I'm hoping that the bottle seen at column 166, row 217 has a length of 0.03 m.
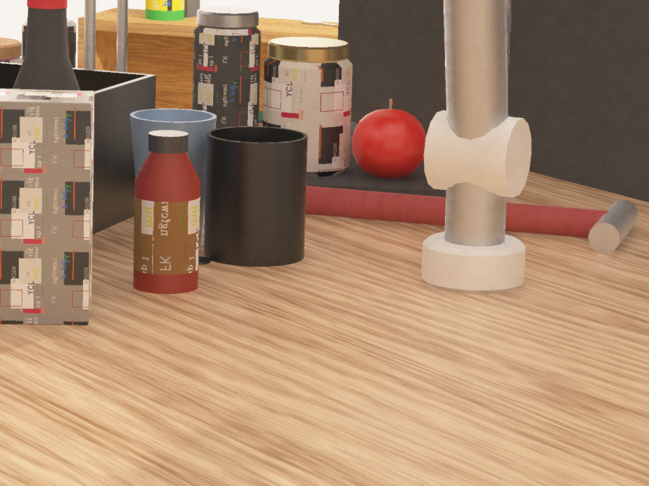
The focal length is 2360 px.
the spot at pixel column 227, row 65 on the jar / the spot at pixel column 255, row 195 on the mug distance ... 0.33 m
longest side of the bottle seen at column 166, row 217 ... 0.12 m
